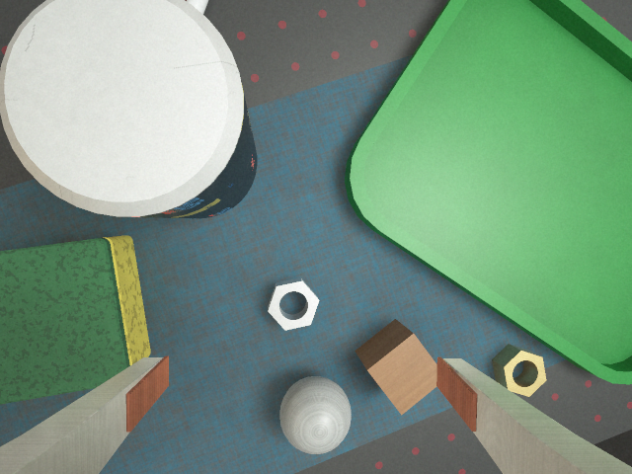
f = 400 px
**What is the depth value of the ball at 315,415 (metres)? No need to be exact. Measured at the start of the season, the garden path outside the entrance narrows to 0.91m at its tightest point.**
0.2

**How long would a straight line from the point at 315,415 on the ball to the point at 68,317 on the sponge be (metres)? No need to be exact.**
0.13

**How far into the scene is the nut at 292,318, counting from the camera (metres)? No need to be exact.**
0.23

